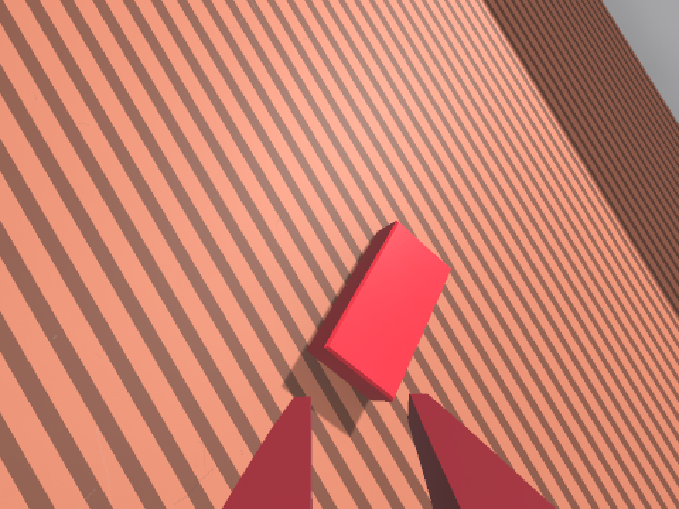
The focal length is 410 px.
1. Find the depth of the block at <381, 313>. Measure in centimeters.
roughly 18.6 cm
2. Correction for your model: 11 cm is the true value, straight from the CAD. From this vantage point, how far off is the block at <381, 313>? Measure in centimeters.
11 cm
